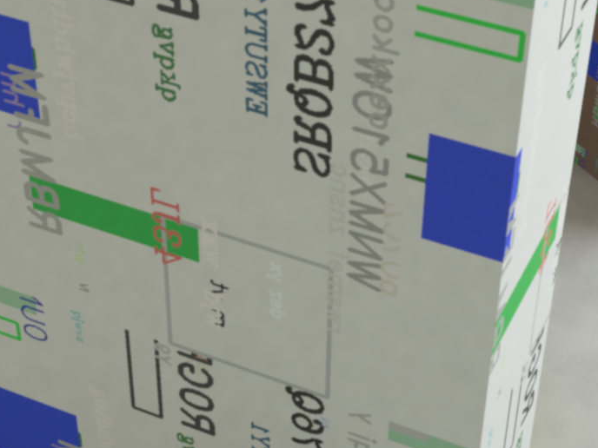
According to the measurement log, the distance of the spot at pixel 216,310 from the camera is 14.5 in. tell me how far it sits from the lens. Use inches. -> The depth is 14.5 in.
